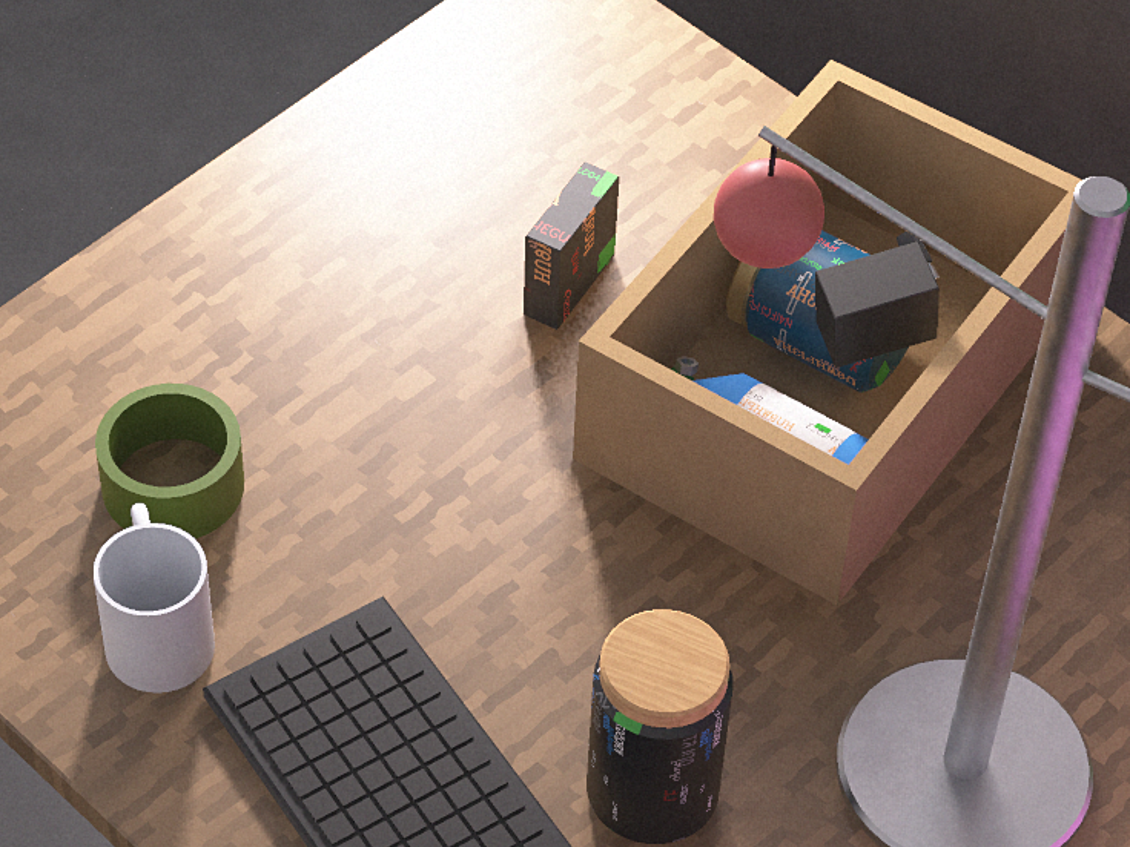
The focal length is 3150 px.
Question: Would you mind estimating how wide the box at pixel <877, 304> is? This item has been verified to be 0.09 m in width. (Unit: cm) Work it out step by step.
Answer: Real size = 9.0 cm (from the question)
So the width is 9.0 cm.
